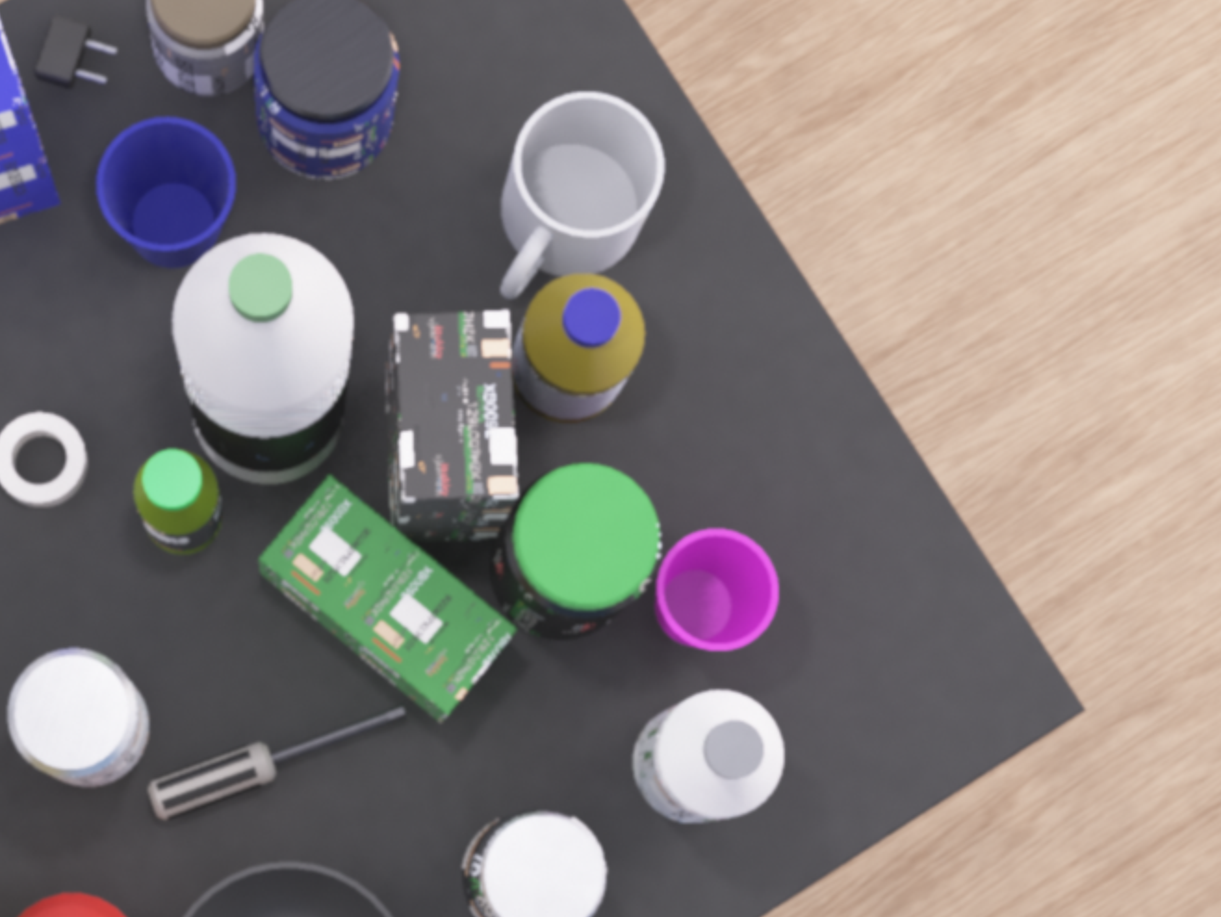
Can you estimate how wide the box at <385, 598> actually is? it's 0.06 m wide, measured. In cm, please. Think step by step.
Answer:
Physical size ≈ 6.0 cm (given)
Answer: 6.0 cm
